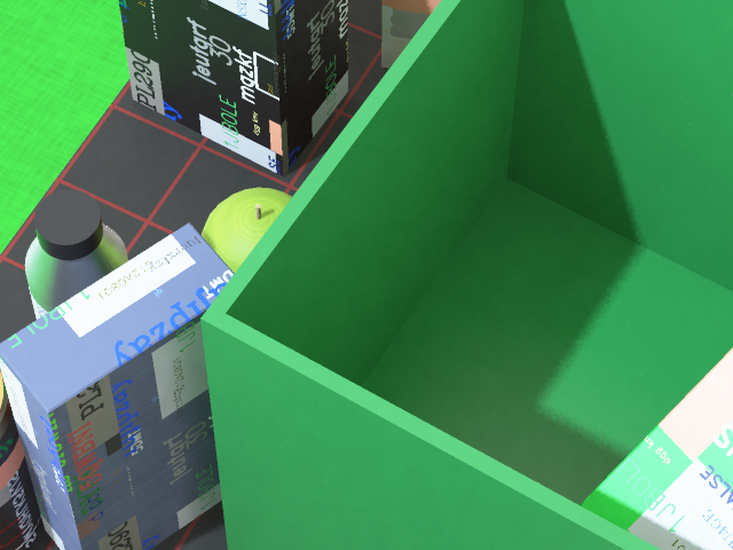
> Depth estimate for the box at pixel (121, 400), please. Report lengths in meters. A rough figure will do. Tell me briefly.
Maybe 0.95 m.
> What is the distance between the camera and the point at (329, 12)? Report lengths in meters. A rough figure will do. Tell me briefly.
It's 1.14 m away.
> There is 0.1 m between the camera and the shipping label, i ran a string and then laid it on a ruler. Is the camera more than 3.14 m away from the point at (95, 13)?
no
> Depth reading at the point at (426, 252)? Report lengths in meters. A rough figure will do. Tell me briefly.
The depth is 1.12 m.
